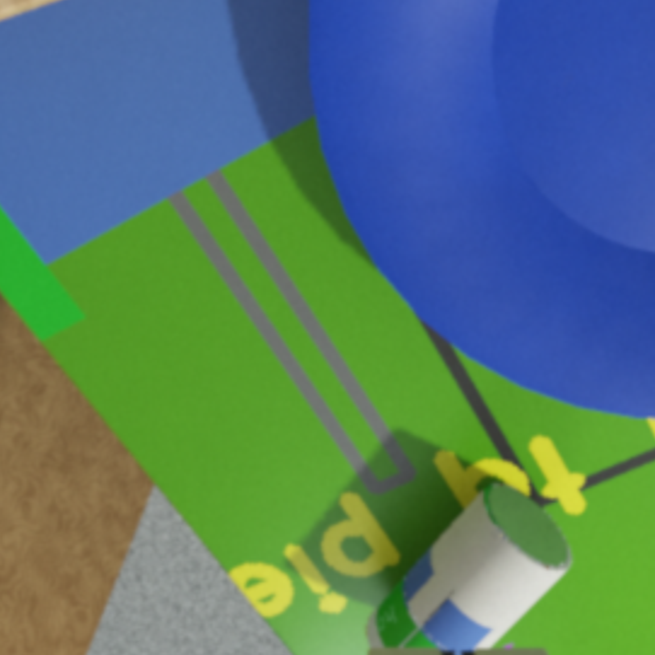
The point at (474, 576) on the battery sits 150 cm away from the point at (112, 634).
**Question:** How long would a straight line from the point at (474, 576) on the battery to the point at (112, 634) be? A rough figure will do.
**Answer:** 150 cm

